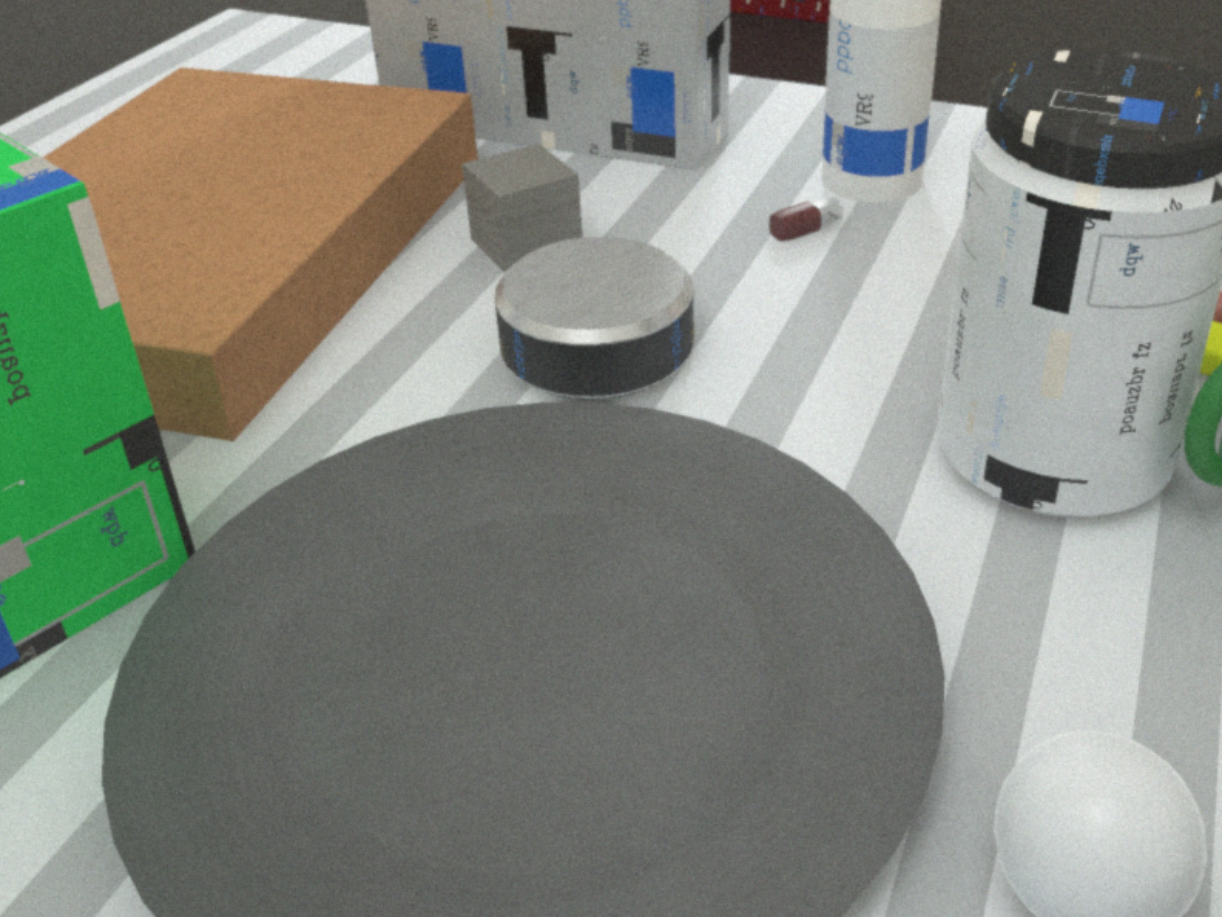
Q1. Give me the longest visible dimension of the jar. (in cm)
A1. 16.4 cm

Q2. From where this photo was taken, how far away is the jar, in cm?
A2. 40.9 cm

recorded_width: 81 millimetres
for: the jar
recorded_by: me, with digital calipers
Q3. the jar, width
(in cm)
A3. 8.1 cm

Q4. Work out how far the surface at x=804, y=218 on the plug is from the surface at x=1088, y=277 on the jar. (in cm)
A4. 23.1 cm

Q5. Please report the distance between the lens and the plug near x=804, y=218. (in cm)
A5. 60.7 cm

